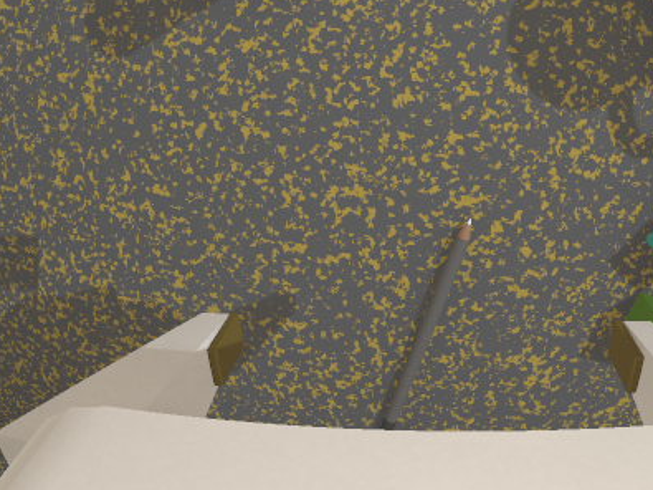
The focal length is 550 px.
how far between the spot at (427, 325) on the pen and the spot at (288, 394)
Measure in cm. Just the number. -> 9.9
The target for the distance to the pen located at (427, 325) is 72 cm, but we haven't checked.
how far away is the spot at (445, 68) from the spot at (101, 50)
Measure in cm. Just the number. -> 17.3
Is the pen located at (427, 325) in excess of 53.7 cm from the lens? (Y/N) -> N
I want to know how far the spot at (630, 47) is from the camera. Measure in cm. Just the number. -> 21.9
